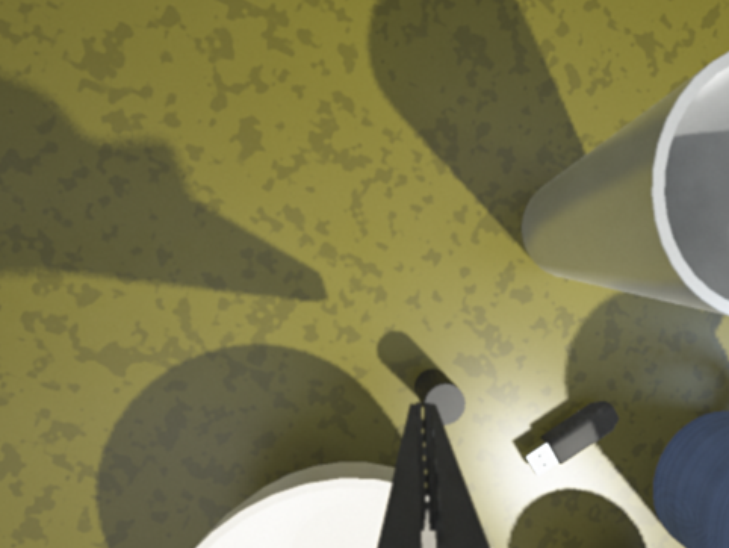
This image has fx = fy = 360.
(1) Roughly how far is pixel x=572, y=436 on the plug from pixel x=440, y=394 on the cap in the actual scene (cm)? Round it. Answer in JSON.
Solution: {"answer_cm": 8}
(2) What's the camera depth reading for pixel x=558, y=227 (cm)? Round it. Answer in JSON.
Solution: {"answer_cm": 13}
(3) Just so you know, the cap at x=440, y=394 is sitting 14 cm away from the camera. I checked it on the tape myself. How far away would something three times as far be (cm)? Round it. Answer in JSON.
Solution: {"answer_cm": 42}
